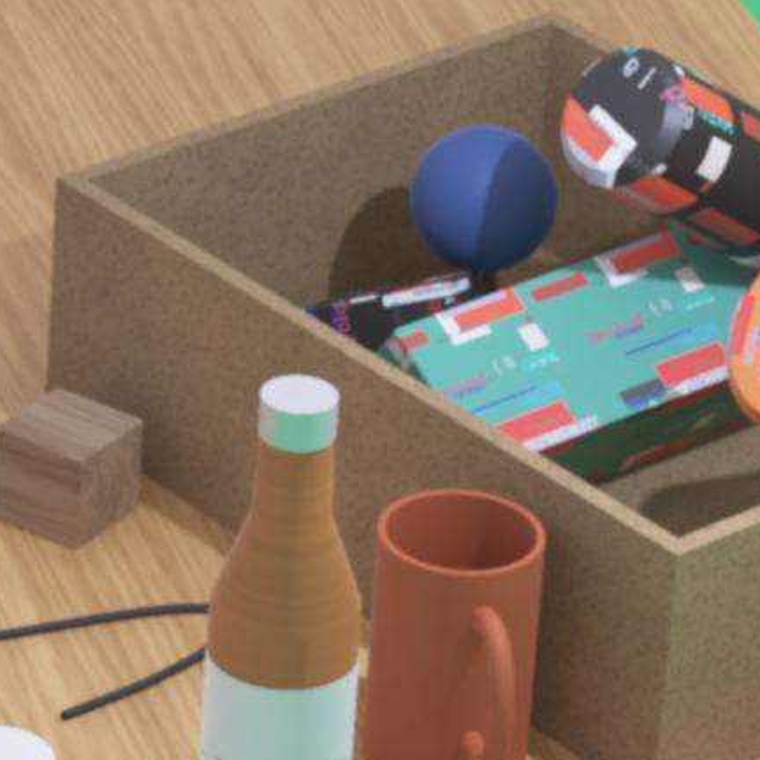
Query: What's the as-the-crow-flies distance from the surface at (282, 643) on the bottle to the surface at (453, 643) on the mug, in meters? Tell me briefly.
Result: Looks like 0.15 metres.
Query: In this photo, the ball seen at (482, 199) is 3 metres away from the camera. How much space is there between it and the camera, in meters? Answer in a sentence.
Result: You said it's 3 metres.
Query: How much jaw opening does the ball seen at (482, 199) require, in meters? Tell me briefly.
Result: 0.06 metres wide.
